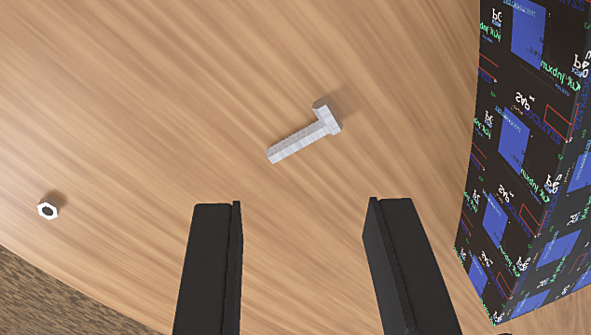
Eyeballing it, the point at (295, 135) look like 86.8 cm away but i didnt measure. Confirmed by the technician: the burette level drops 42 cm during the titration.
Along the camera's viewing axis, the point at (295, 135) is 20.4 cm out.
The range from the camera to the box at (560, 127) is 14.1 cm.
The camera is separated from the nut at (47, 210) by 20.9 cm.
